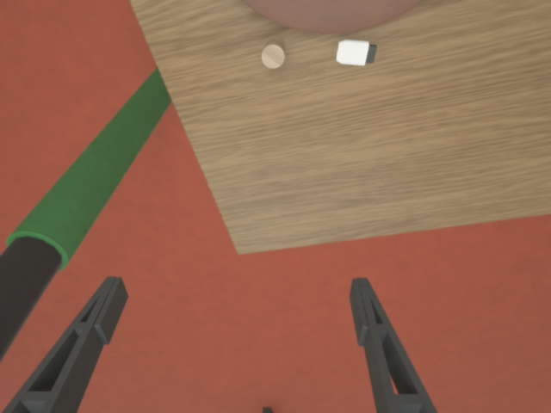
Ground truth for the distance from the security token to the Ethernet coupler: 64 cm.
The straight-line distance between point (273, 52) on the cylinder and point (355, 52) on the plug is 8 cm.
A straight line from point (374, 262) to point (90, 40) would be 135 cm long.
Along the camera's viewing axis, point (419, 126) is 42 cm out.
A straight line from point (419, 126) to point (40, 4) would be 113 cm long.
